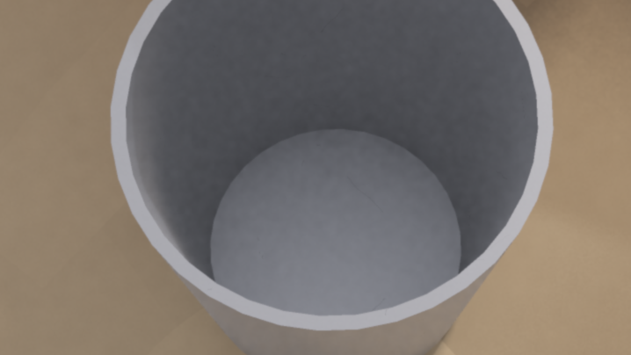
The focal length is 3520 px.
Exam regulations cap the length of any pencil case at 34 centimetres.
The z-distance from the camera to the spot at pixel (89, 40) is 81 centimetres.
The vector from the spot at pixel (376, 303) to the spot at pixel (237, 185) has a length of 4 centimetres.
